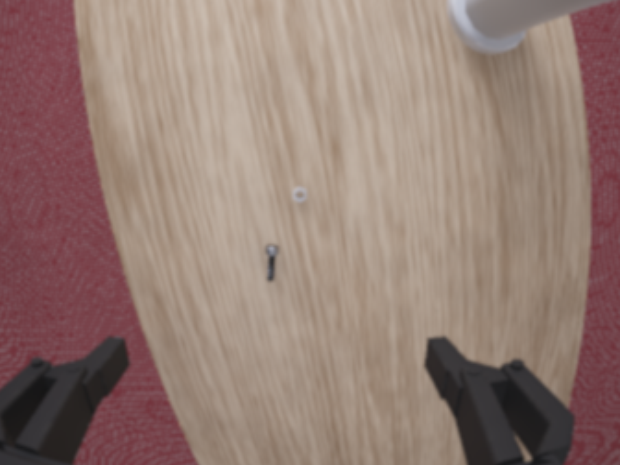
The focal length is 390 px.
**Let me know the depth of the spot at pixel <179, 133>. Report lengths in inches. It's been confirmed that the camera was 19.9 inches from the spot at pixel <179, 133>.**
19.9 inches

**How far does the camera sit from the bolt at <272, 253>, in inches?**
20.8 inches

